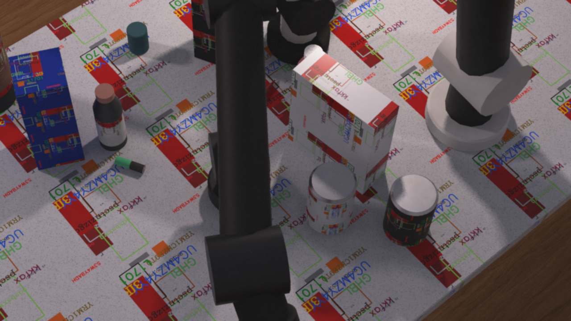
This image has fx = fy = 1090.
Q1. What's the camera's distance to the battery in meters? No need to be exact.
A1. 1.8 m

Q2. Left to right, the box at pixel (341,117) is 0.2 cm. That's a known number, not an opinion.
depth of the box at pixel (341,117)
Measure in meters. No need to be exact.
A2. 1.7 m

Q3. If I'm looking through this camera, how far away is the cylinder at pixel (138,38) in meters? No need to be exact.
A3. 1.9 m

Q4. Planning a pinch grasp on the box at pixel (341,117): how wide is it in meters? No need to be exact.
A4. 0.2 cm can't be right. It looks like about 0.2 m.

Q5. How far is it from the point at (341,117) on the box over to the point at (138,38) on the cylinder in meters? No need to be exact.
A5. 0.4 m

